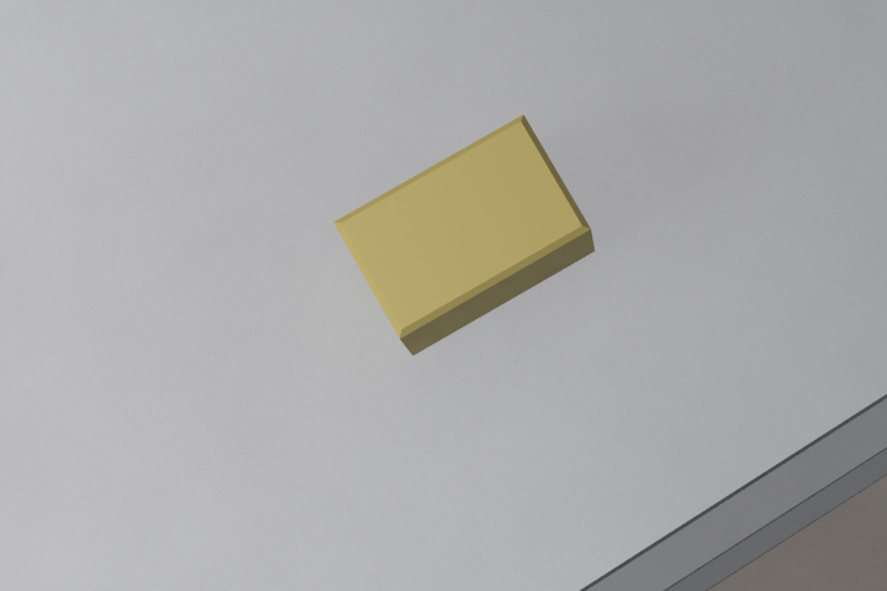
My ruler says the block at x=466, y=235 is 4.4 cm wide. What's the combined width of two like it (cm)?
8.8 cm

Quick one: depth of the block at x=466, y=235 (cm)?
51.9 cm

